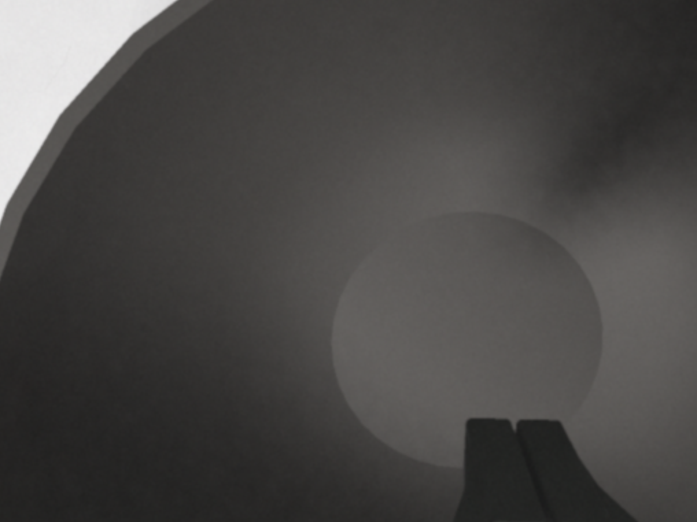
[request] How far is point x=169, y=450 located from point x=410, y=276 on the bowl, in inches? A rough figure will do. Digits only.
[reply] 3
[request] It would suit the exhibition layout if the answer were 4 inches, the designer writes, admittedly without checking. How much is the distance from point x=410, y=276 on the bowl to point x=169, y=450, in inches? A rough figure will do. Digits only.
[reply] 3
